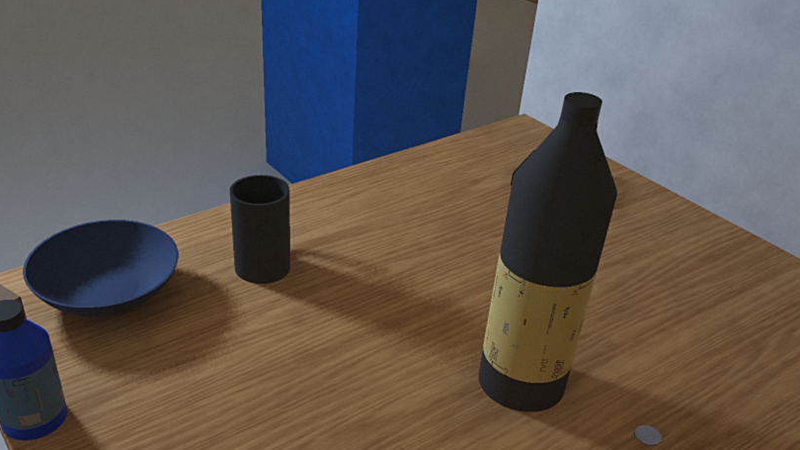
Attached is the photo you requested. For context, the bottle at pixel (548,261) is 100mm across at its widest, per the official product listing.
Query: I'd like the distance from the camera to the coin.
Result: 911mm
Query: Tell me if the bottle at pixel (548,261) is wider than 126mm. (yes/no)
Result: no
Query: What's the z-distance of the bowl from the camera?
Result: 1148mm
